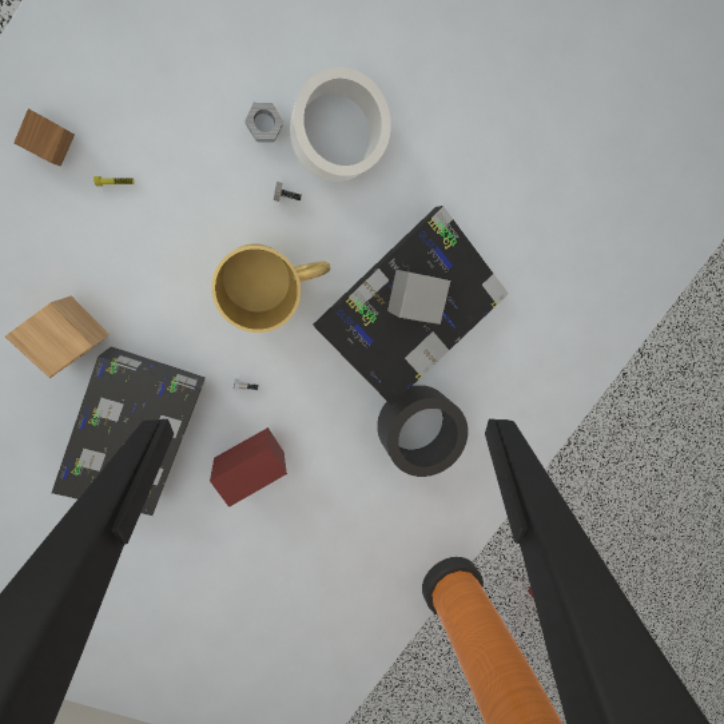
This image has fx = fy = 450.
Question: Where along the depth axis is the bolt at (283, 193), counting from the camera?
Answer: 18.4 inches

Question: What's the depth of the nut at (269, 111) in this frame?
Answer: 17.4 inches

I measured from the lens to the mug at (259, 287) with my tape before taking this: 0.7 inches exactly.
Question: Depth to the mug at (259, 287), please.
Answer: Roughly 19.5 inches. The 0.7 inches figure must have the wrong number or unit.

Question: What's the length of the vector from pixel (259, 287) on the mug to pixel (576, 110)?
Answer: 16.7 inches

